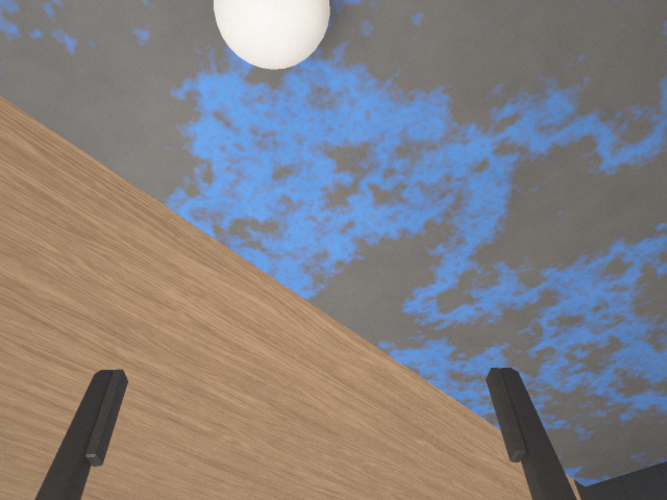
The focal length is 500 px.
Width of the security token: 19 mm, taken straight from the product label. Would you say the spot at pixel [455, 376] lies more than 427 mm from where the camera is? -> yep
